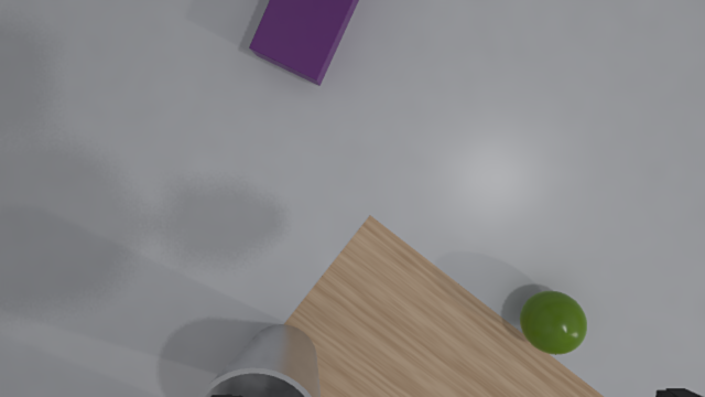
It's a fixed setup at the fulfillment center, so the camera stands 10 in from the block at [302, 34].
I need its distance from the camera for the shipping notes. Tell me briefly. 10 in from the camera.
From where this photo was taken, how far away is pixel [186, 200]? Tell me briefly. Depth: 11.3 in.
